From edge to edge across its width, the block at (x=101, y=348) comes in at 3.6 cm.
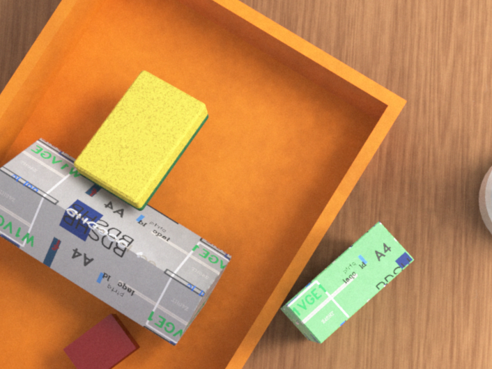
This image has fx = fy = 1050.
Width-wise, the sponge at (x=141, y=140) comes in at 6.7 cm.
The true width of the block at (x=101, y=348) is 3.6 cm.
